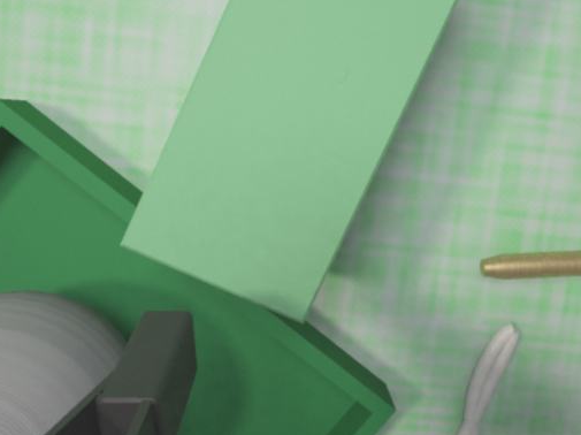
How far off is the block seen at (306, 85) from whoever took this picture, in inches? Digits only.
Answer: 5.4
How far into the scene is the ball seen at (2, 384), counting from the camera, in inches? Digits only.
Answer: 5.7
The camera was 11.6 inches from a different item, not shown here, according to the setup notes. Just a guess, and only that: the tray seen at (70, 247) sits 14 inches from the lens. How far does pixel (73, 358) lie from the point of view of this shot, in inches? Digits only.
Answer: 6.1
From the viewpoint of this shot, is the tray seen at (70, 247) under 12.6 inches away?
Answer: yes
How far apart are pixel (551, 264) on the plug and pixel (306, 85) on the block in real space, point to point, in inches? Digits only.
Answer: 4.4
